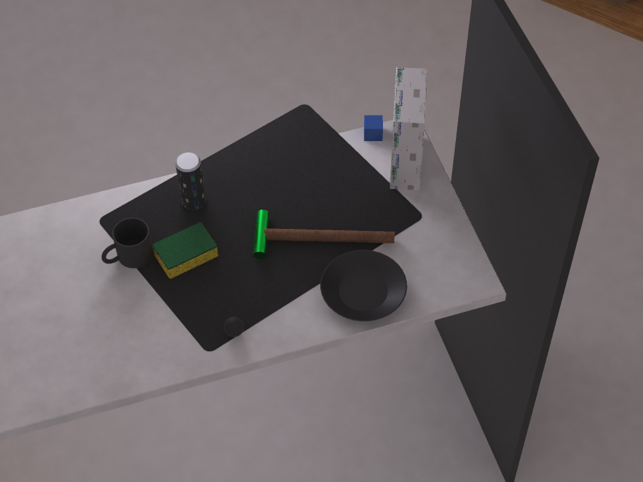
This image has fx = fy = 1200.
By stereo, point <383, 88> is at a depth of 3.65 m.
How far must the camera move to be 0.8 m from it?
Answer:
2.85 m
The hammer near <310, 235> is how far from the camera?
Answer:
Approximately 2.24 m
